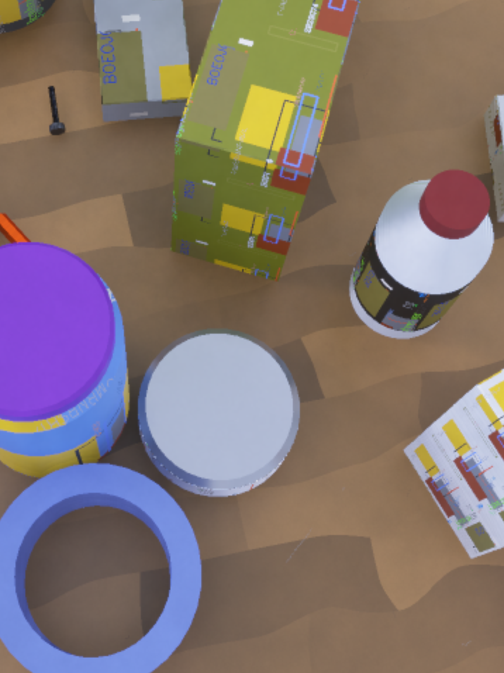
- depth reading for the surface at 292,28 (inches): 21
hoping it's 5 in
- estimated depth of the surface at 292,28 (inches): 21
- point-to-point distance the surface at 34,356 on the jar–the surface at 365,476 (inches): 9
